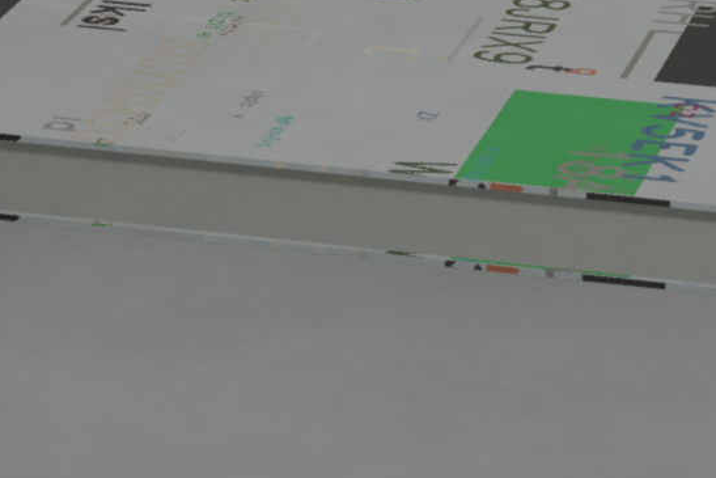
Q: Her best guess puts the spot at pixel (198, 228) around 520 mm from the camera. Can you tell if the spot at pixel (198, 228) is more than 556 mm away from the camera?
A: Yes
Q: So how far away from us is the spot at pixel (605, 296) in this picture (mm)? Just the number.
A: 675
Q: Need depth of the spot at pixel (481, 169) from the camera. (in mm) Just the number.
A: 685
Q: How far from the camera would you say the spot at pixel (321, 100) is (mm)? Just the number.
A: 715
